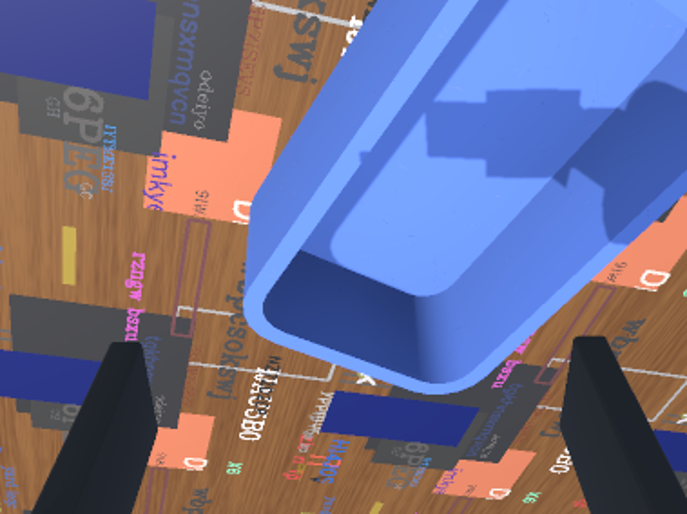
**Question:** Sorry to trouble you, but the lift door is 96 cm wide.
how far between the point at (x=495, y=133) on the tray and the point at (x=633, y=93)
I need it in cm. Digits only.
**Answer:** 4.2

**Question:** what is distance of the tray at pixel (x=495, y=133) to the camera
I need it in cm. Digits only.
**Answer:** 23.8

